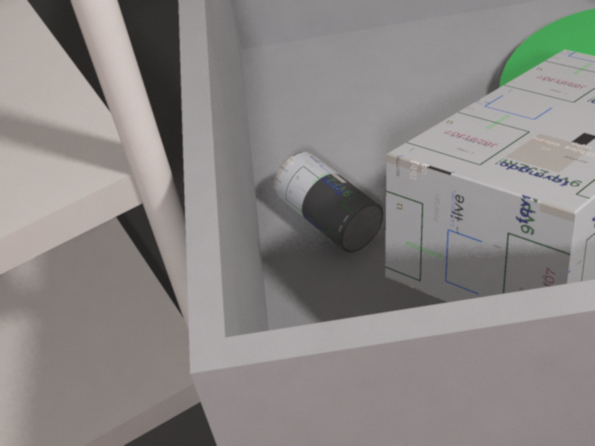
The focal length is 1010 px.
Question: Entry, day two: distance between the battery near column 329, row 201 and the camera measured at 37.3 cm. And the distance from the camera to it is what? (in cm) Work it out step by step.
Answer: Depth = 37.3 cm (from the question)
Answer: 37.3 cm
